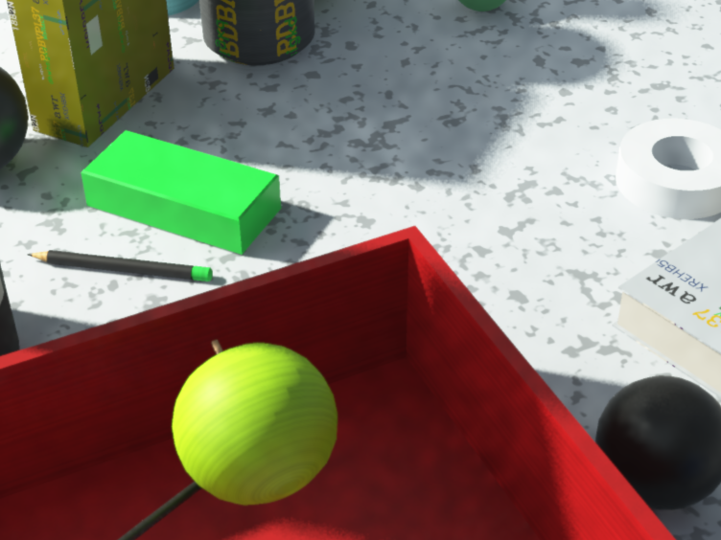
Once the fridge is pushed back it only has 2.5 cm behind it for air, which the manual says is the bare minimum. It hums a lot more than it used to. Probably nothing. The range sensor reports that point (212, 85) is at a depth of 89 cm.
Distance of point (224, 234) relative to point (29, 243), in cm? 11.5 cm
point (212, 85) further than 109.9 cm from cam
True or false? false
